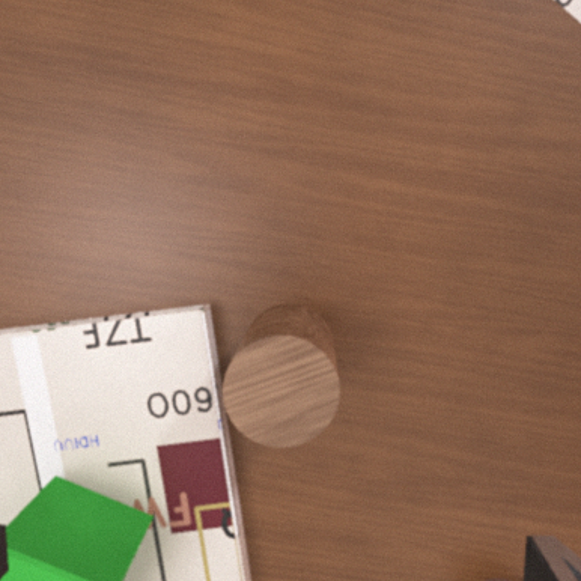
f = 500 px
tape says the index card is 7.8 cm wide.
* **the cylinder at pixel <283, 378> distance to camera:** 15.6 cm.
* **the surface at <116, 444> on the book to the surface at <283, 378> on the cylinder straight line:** 8.8 cm.
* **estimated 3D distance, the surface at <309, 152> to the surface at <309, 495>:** 14.4 cm.
